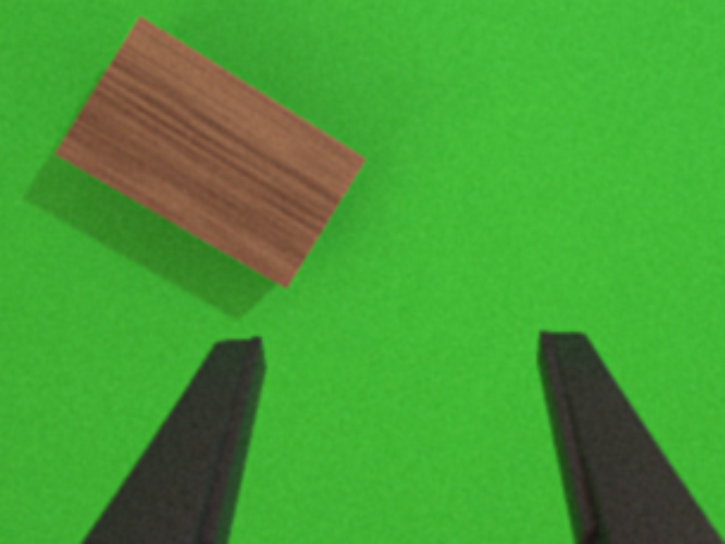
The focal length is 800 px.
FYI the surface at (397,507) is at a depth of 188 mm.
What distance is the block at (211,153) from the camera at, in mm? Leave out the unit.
156

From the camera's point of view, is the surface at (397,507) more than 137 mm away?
Yes

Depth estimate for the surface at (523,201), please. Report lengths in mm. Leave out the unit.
183

